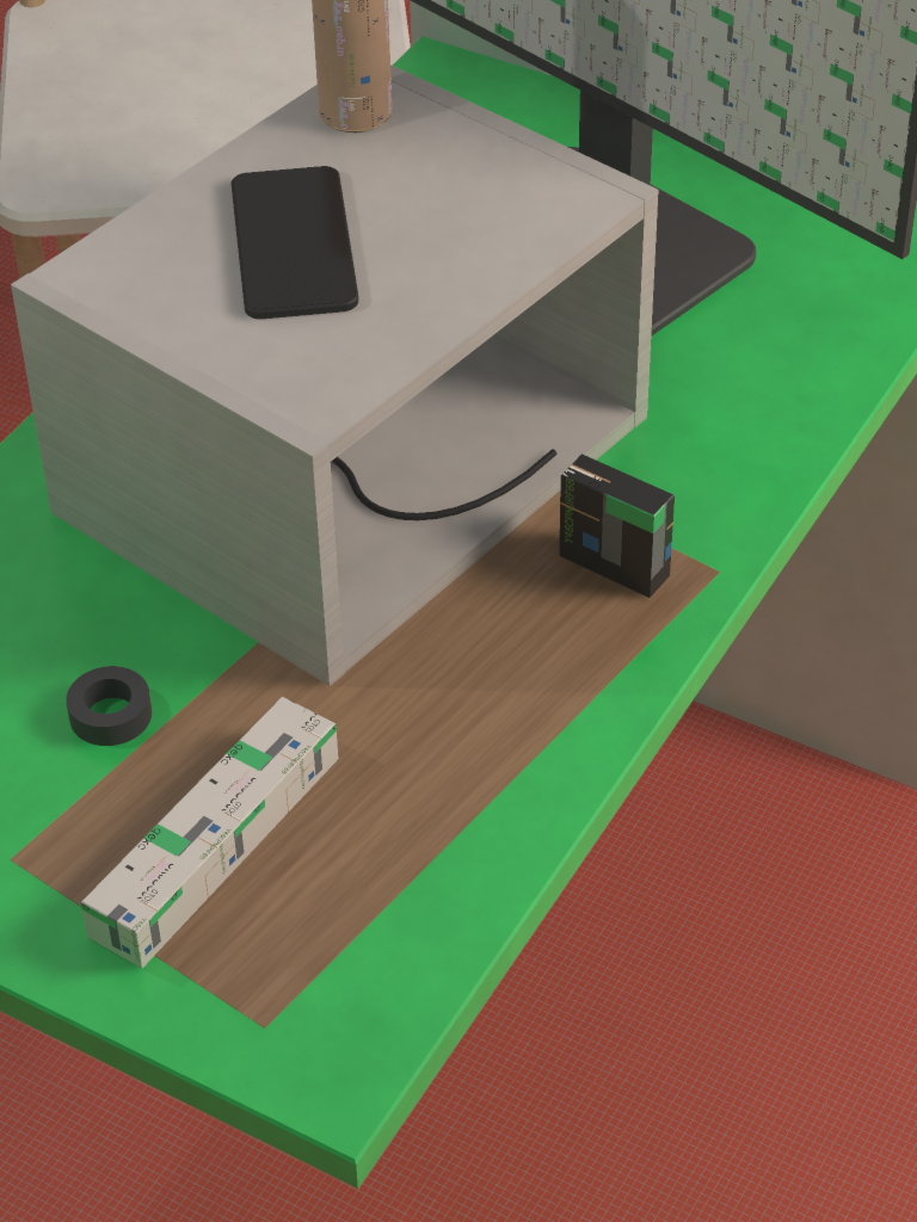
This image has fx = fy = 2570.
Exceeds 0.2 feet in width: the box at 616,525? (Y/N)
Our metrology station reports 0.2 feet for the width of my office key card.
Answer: Y
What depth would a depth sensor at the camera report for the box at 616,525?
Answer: Looks like 5.8 feet.
